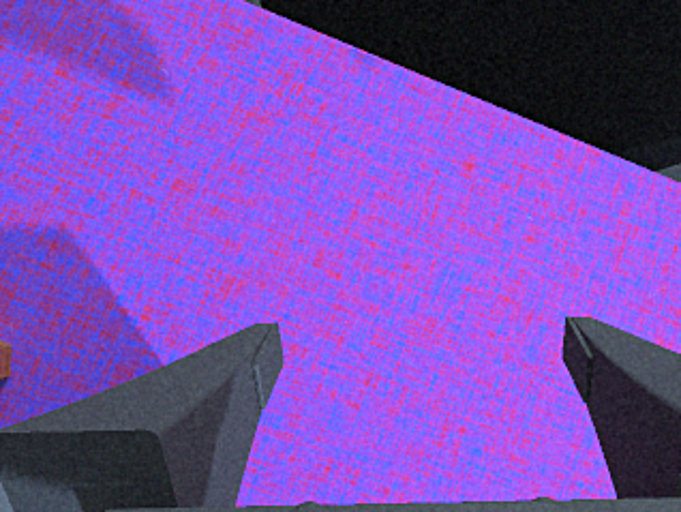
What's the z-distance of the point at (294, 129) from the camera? about 19.3 cm
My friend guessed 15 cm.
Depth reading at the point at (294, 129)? about 19.3 cm
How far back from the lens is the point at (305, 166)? about 19.3 cm
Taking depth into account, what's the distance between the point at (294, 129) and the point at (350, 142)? about 2.4 cm
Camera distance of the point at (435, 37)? about 76.1 cm
